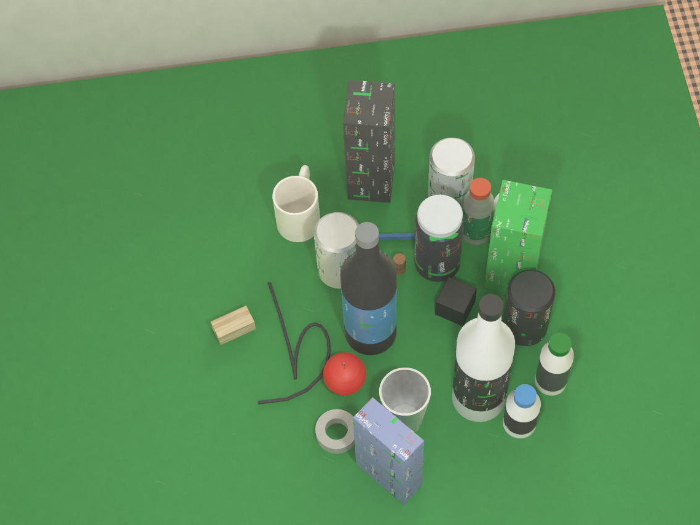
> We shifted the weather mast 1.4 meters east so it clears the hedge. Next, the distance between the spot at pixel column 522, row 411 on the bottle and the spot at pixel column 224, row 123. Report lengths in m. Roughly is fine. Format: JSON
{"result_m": 0.7}
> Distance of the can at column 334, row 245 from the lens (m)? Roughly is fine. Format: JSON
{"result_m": 2}
